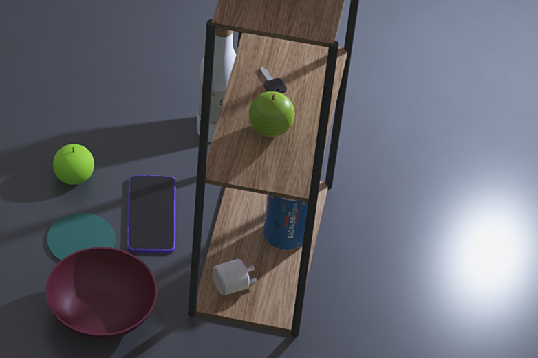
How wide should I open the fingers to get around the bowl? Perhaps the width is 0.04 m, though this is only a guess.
0.16 m
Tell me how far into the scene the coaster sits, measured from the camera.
2.96 m
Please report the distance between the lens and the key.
2.75 m
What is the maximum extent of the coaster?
0.1 m
